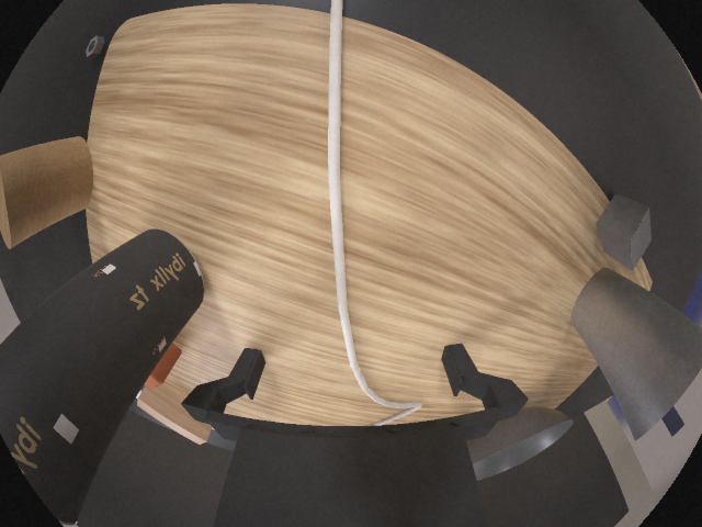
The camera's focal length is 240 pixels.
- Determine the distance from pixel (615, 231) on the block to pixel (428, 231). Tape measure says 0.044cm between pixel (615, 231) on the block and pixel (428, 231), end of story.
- About 12.1cm, going by the photo. Is 0.044cm a typo?
